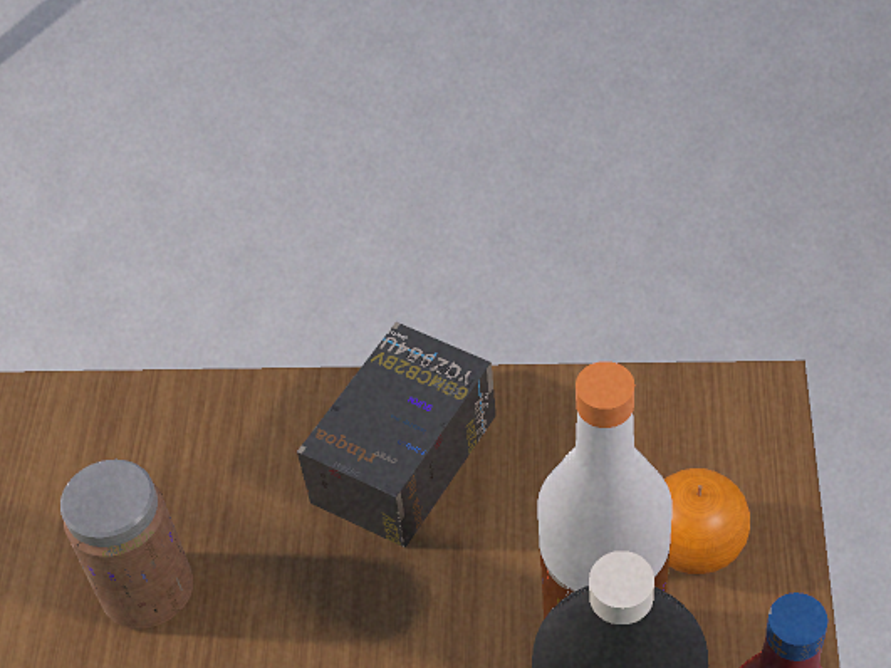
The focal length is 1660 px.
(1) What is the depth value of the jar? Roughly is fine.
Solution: around 1.02 meters
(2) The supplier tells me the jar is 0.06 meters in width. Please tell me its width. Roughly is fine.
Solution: 0.06 meters
